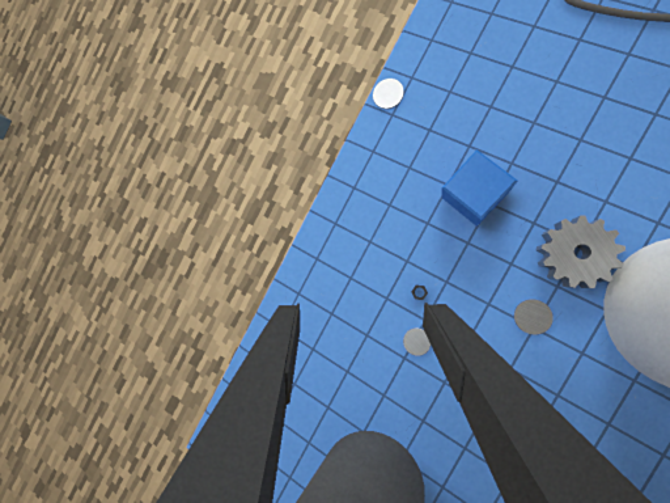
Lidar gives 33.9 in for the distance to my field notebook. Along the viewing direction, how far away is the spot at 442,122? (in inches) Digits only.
10.1

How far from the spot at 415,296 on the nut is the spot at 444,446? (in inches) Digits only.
3.9

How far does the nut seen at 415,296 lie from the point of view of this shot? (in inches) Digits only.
9.8

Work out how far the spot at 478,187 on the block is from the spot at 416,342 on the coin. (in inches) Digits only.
4.2

